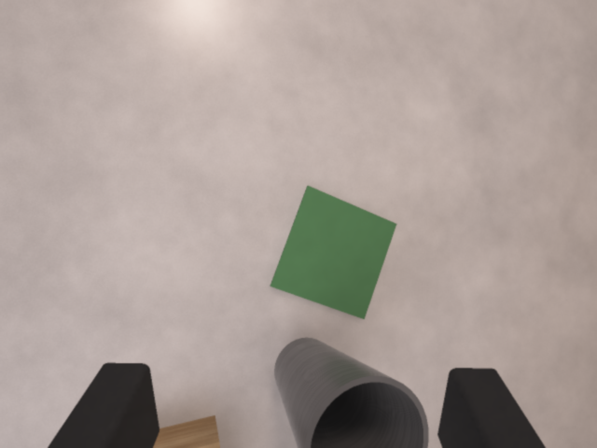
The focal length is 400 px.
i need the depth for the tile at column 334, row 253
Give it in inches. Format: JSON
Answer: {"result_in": 12}
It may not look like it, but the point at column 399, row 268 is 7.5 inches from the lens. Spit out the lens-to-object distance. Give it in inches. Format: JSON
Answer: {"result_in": 7.5}
